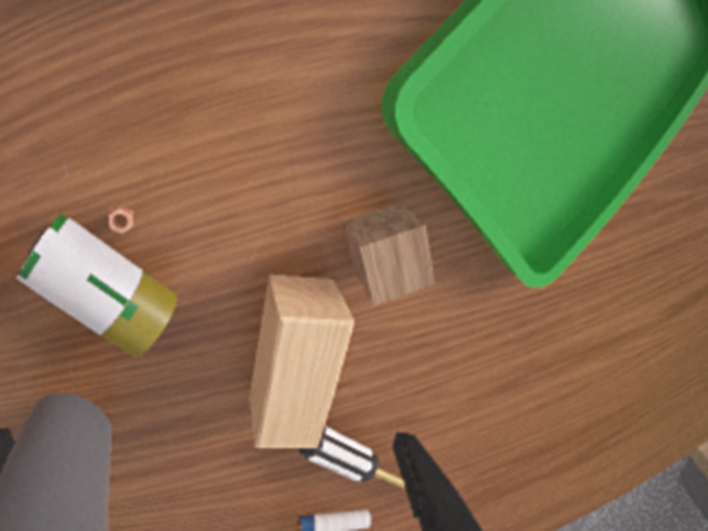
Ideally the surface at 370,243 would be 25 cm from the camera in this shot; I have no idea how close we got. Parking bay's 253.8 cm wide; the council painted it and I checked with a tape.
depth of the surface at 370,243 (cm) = 18.7
